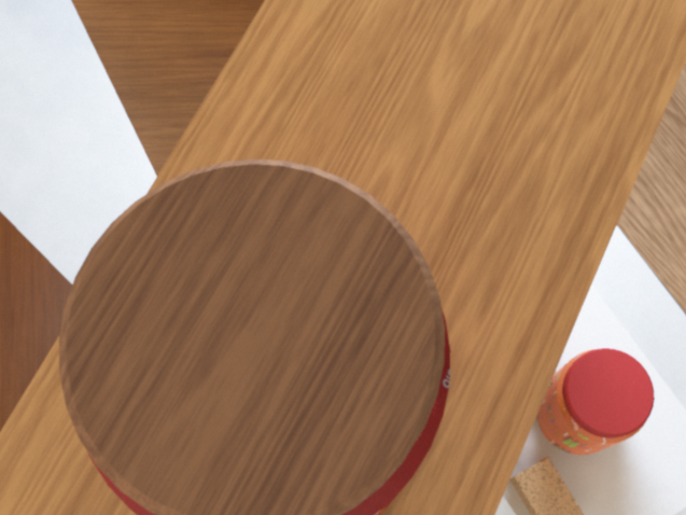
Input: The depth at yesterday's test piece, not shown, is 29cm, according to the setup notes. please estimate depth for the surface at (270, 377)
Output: 15.9cm
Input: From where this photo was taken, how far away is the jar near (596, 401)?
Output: 78.5cm
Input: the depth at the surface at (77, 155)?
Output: 99.8cm
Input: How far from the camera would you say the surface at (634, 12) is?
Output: 34.7cm
